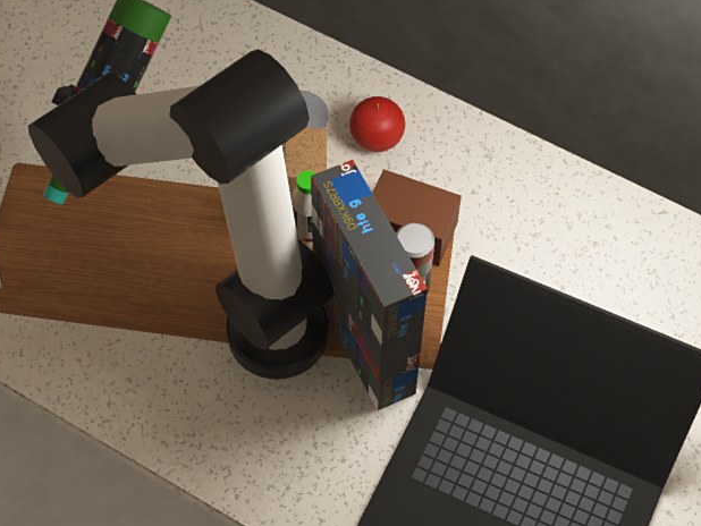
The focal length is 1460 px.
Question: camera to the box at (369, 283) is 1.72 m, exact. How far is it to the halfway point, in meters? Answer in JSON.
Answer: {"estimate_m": 0.86}

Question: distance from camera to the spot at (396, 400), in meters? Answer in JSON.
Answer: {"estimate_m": 1.95}

